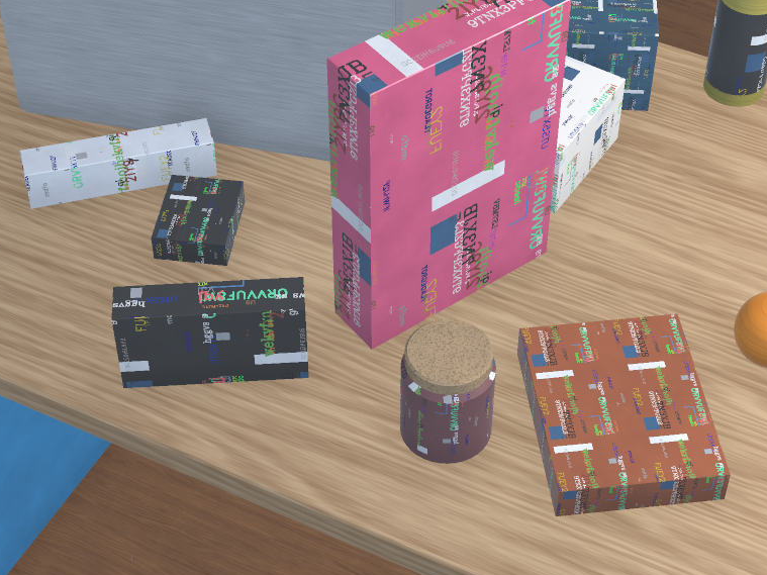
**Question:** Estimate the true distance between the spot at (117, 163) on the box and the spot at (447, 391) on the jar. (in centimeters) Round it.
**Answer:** It's about 45 centimetres.

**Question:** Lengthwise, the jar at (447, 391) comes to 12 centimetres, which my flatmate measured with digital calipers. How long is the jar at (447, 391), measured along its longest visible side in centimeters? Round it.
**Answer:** That's given as 12 centimetres.

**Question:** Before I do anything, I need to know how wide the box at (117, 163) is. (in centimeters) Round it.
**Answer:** 5 centimetres

